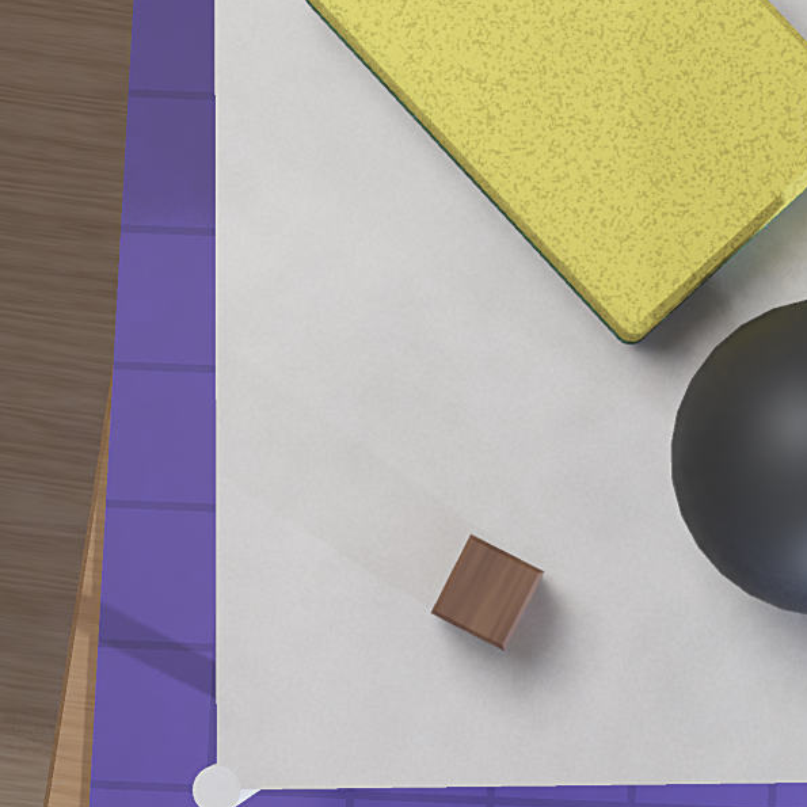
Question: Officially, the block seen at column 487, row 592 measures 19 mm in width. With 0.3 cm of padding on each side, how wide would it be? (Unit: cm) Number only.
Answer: 2.5

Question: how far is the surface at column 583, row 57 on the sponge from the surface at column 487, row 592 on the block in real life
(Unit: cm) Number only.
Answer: 12.7

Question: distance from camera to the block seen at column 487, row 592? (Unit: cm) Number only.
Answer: 64.1

